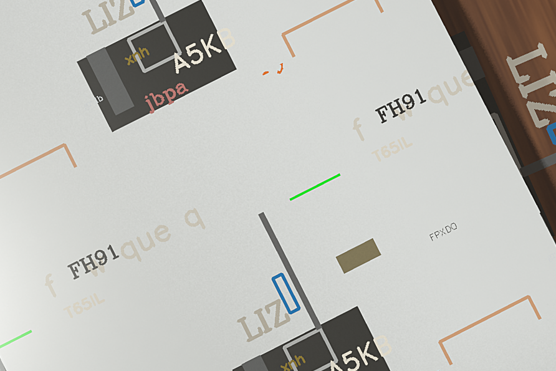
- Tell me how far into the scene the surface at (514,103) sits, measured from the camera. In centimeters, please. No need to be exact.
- 47 cm
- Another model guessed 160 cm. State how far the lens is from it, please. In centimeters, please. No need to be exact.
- 47 cm
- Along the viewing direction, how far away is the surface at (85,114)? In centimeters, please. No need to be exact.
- 43 cm
